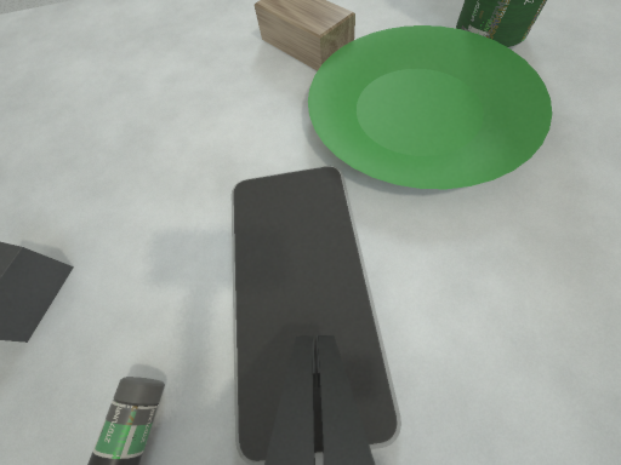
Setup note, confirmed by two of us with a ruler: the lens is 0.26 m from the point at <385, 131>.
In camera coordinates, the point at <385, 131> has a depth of 0.26 m.
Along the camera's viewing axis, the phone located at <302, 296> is 0.2 m out.
